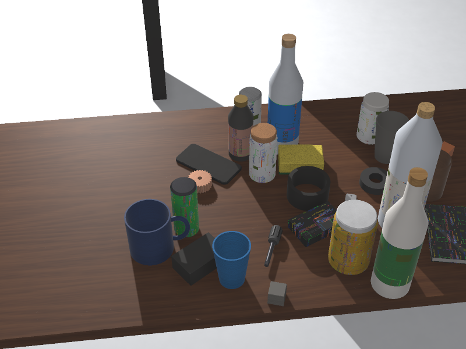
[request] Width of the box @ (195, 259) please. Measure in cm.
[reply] 8
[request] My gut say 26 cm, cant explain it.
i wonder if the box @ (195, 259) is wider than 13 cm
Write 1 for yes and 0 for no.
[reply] 0
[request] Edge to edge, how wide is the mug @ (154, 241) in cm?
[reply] 13
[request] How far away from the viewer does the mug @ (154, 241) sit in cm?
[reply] 132
